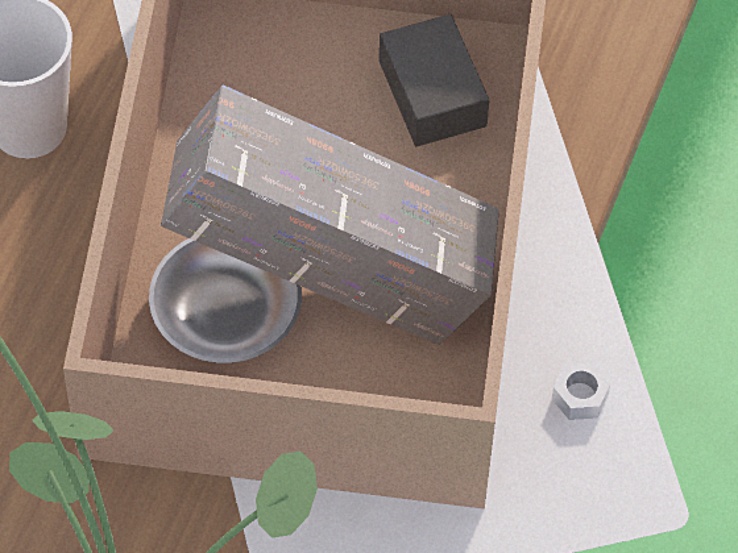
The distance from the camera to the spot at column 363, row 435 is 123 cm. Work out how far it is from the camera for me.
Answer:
123 cm
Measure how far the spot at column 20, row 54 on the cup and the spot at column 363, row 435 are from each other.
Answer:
approximately 28 cm
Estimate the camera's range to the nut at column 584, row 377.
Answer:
approximately 131 cm
